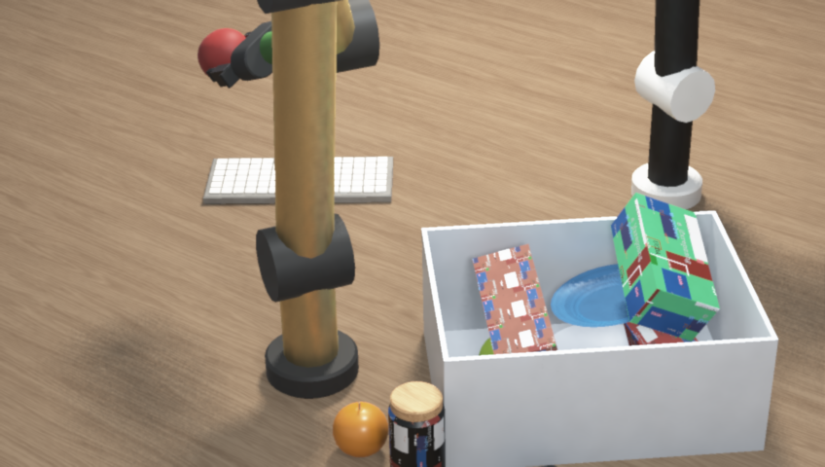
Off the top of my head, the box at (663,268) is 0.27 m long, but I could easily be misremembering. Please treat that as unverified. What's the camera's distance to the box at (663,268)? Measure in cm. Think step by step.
Real size ~ 19.1 cm
Edge pixels: (651, 197), (678, 337)
Size in pixels = sqrt((678 - 651)**2 + (337 - 197)**2) = 143 px
Focal length ~ 1530 px
Distance = focal length * real size / size in pixels = 1530 * 19.1 / 143 = 204.4 cm
